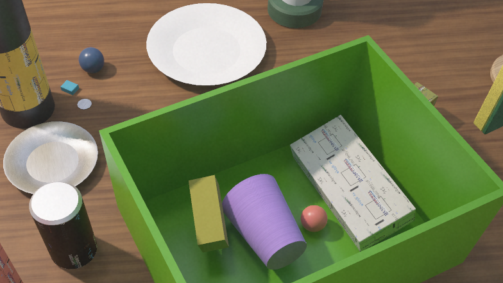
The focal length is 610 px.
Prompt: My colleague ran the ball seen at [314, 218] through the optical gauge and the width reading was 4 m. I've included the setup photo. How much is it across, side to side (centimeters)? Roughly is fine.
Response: I think there's been a mix-up: it looks like 4 centimetres, not 4 m.

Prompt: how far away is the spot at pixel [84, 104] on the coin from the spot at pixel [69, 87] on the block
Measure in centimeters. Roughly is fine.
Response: About 4 centimetres apart.

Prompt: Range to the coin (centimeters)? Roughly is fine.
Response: The coin sits about 102 centimetres away.

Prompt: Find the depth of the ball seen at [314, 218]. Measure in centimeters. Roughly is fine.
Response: Depth: 85 centimetres.

